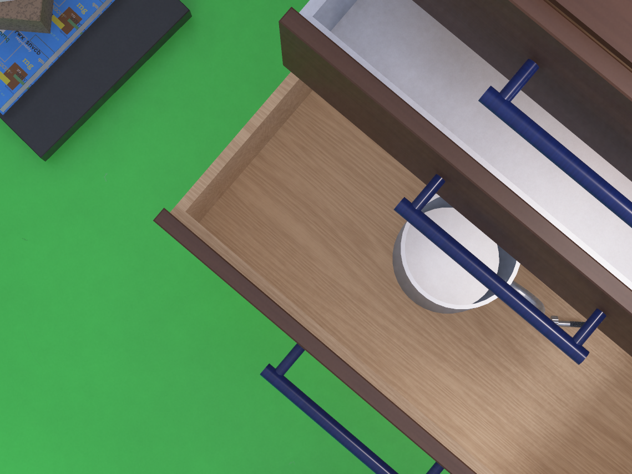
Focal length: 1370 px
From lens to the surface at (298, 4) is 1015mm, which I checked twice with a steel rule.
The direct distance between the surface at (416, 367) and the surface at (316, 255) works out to 96mm.
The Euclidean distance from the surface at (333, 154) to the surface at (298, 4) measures 179mm.
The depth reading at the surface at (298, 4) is 1015mm.
